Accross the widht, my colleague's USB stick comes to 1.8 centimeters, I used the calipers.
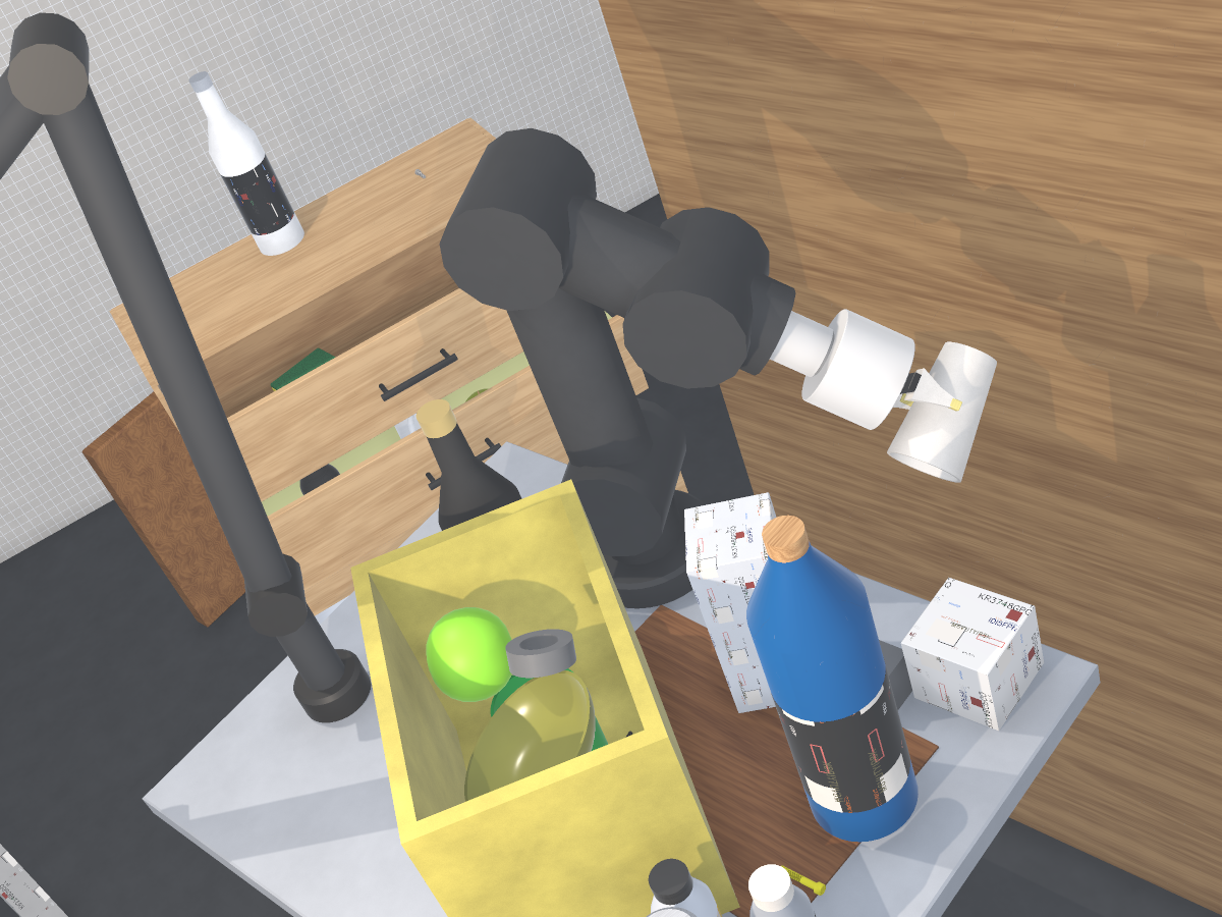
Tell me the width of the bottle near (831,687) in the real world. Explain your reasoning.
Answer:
Depth ≈ 115.3 cm
Endpoints: (772, 696), (883, 659)
Apparent size = √((883 - 772)² + (696 - 659)²) = 117 px
Focal length ≈ 1580 px
Physical size = depth · apparent size / focal length = 115.3 · 117 / 1580 = 8.5 cm
